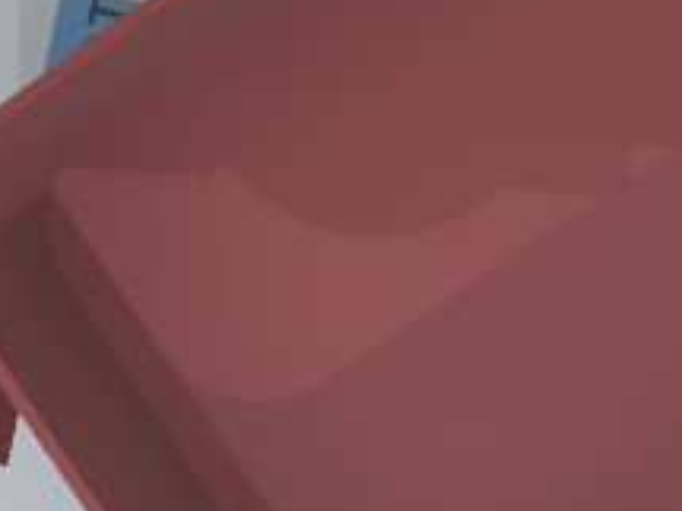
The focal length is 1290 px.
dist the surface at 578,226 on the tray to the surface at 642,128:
1.9 cm.
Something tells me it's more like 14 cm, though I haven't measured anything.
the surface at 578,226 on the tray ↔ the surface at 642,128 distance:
1.9 cm.
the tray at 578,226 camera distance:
21.6 cm.
